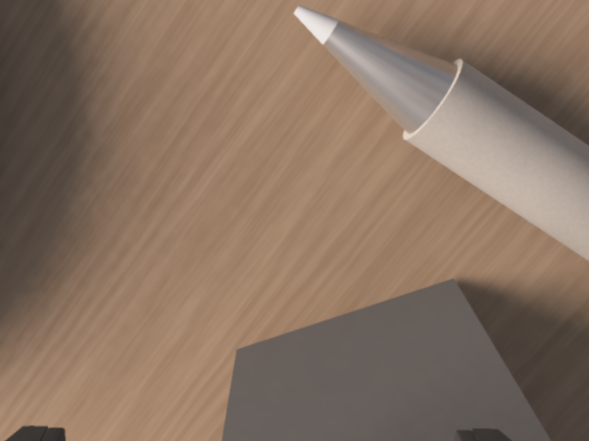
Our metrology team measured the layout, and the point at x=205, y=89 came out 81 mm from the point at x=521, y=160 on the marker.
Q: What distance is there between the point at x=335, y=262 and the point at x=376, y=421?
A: 63 mm
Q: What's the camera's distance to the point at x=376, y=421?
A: 158 mm
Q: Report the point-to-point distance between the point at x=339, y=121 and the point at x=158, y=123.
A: 48 mm
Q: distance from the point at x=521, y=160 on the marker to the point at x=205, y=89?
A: 81 mm
